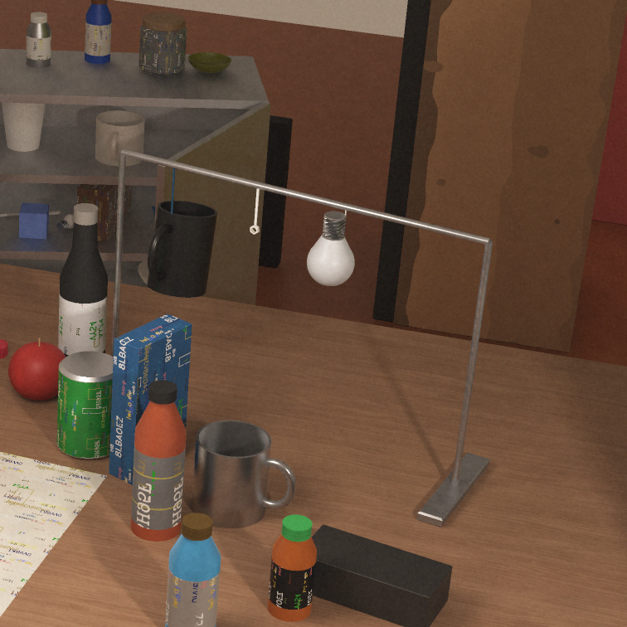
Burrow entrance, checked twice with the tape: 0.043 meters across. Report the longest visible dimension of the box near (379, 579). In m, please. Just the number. 0.14
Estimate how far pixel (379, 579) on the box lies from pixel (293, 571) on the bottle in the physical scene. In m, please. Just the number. 0.09
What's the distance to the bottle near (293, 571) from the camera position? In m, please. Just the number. 1.73
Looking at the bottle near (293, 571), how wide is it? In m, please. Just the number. 0.04
